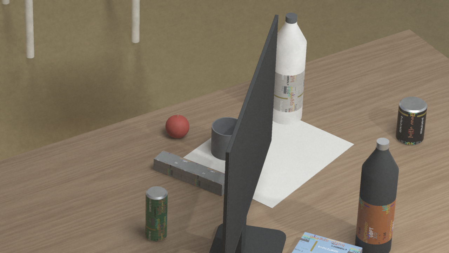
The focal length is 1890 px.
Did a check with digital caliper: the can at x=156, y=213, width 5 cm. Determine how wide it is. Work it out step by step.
True size = 5.0 cm (your figure)
No estimate is needed, so the answer is 5.0 cm.
